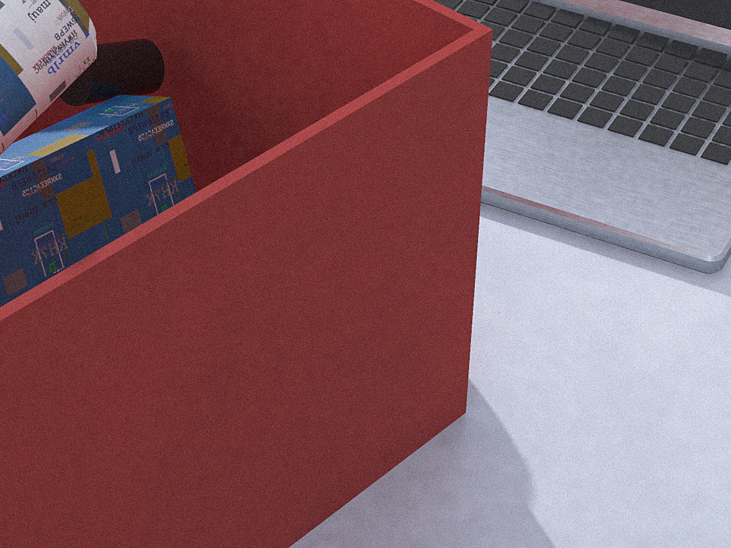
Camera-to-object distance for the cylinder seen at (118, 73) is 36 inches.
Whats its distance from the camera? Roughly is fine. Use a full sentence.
The camera sees the cylinder seen at (118, 73) at a depth of 36 inches.
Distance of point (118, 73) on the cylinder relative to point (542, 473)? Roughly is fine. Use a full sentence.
As the crow flies, point (118, 73) on the cylinder to point (542, 473) is 11 inches.
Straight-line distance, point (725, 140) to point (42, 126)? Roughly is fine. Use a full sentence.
Measured point to point, point (725, 140) and point (42, 126) are 16 inches apart.
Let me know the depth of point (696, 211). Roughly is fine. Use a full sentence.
The distance between the lens and point (696, 211) is 42 inches.
